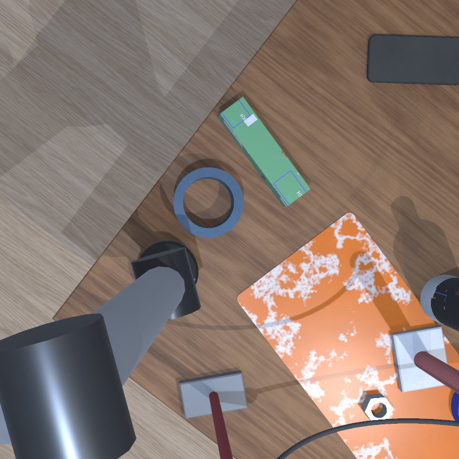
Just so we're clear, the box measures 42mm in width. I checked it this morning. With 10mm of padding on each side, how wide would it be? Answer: 62mm
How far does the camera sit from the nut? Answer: 828mm
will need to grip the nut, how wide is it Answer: 38mm
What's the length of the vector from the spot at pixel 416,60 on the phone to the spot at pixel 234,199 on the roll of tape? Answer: 312mm
